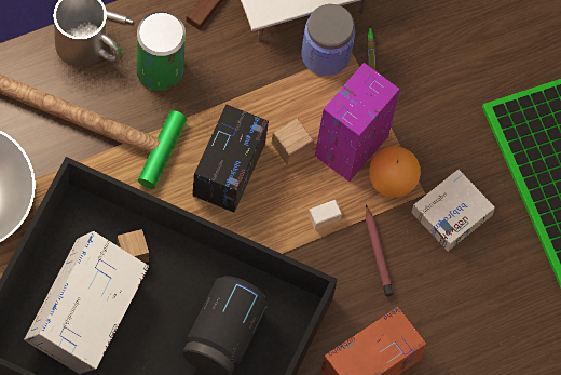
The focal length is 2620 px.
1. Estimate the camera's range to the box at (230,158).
3.52 meters
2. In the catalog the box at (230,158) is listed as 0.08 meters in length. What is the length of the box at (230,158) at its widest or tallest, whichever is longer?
0.08 meters
